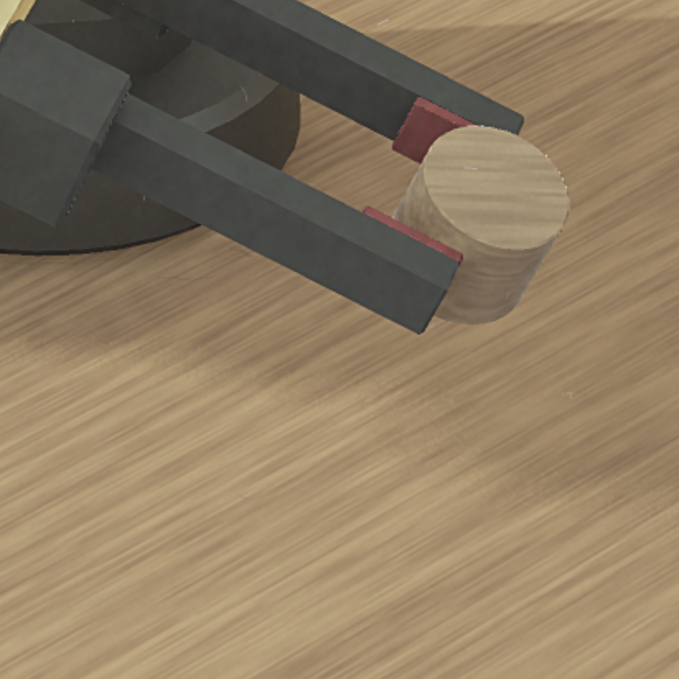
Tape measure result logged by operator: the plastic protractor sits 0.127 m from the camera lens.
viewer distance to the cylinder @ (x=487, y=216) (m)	0.812
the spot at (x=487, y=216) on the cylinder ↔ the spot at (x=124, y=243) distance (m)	0.448
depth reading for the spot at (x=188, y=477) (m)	1.171
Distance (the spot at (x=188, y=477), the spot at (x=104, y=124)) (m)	0.383
